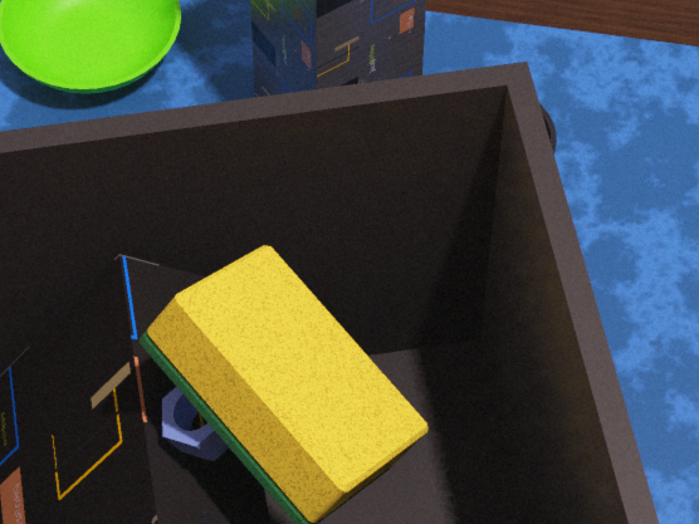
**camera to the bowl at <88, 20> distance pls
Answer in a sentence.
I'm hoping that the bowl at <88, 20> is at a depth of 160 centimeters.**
The depth of the bowl at <88, 20> is 132.8 centimeters.

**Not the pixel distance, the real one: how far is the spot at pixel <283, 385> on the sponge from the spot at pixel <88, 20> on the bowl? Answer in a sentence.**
The segment joining the spot at pixel <283, 385> on the sponge and the spot at pixel <88, 20> on the bowl has a length of 44.2 centimeters.

